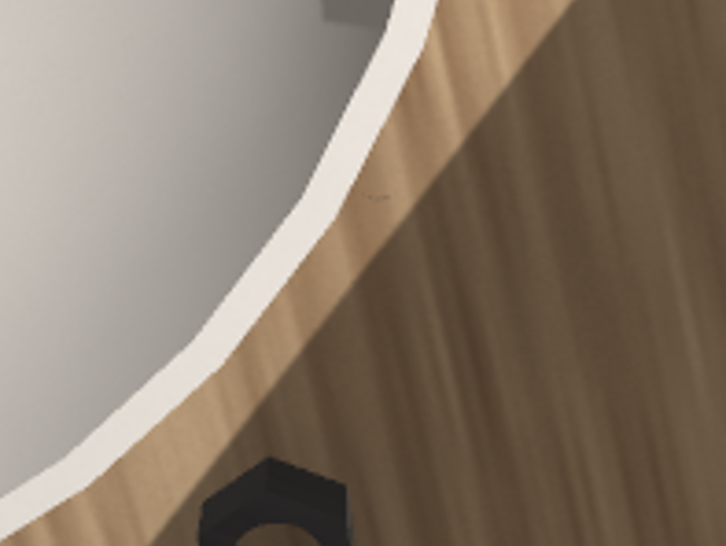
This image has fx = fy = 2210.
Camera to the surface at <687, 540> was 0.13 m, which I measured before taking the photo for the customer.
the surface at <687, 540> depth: 0.13 m
